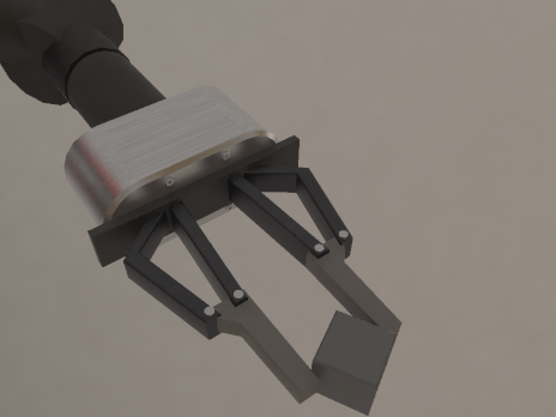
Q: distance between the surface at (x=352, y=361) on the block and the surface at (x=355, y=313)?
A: The distance is about 0.035 m.
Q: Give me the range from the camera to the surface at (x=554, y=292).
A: Approximately 1.272 m.
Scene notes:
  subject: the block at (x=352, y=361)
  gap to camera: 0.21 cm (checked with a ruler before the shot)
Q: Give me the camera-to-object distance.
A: It looks closer to 0.209 m, so I'd double-check that 0.21 cm.
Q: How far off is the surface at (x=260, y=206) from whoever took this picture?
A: 0.274 m from the camera.
